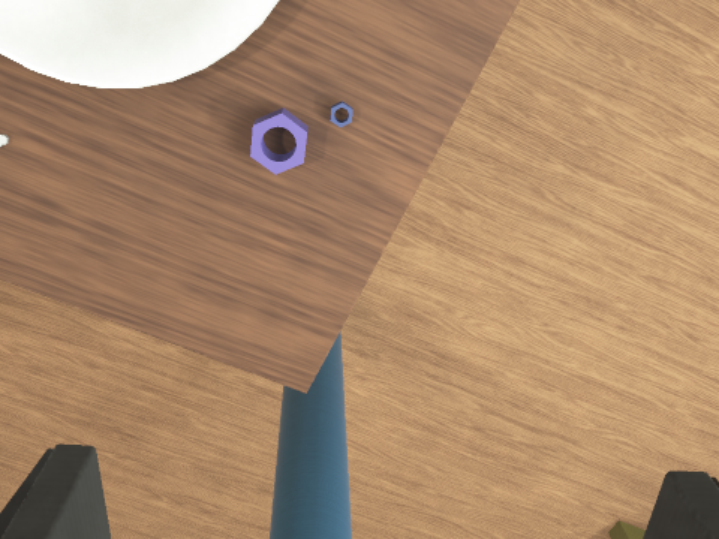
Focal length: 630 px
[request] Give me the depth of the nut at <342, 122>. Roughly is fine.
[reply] About 0.38 m.
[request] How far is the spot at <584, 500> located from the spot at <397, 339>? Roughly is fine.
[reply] That's roughly 0.59 m.
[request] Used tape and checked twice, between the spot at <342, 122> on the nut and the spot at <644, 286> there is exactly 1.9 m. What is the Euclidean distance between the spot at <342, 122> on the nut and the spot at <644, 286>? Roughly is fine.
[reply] No need to estimate: it's 1.9 m.
